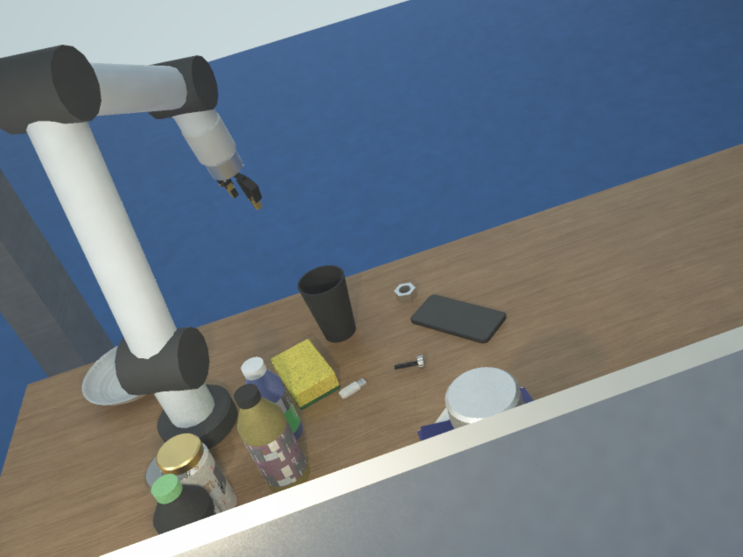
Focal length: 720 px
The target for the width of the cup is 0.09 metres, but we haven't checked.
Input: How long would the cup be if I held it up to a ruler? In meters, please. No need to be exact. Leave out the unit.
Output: 0.12
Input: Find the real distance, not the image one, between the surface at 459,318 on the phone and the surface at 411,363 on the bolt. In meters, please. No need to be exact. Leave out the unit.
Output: 0.12
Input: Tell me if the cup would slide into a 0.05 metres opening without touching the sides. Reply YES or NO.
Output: NO
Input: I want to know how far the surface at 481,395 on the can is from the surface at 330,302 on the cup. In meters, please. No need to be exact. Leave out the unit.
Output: 0.38
